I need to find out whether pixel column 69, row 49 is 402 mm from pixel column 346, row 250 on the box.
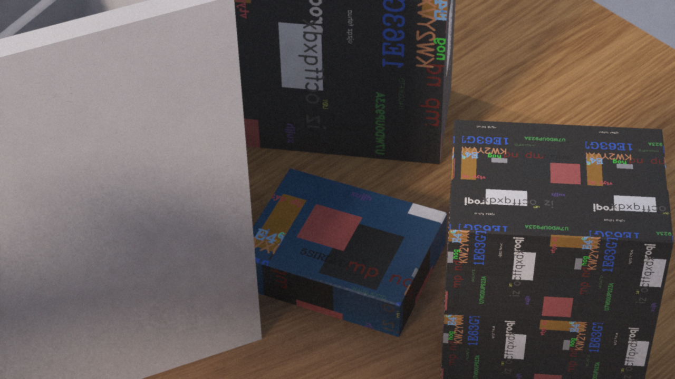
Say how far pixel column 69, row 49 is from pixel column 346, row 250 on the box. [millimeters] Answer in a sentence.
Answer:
The direct distance between pixel column 346, row 250 on the box and pixel column 69, row 49 works out to 227 mm.
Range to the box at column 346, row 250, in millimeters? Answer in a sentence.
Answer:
In camera coordinates, the box at column 346, row 250 has a depth of 768 mm.
